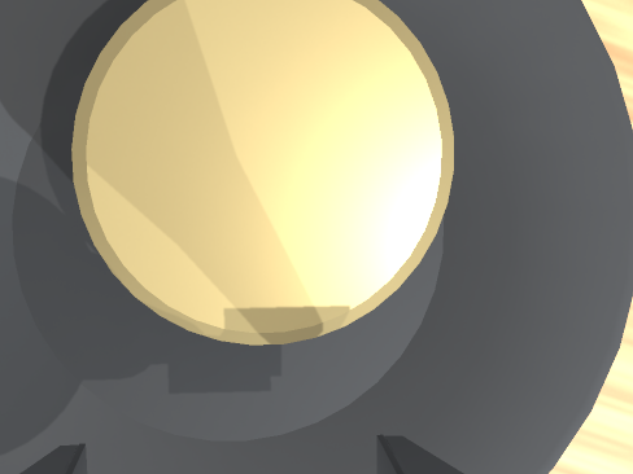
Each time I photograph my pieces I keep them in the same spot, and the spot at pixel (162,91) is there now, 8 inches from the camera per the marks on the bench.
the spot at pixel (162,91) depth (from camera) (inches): 8
